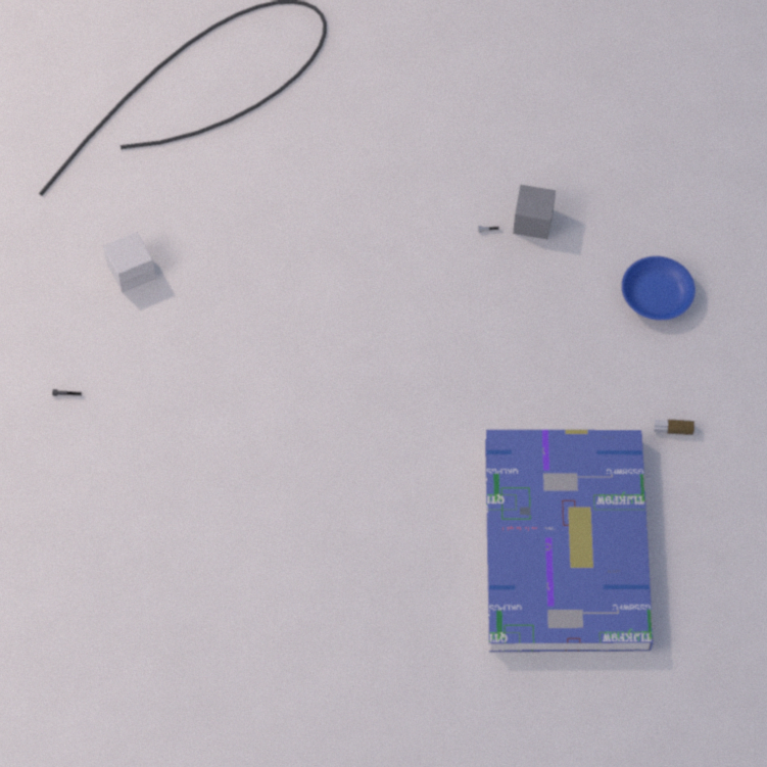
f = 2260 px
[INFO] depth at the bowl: 256 cm
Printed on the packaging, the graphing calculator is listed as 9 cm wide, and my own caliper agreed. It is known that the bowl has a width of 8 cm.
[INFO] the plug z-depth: 237 cm
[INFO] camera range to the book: 229 cm
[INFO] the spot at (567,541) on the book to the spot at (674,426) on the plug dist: 18 cm
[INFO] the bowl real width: 8 cm
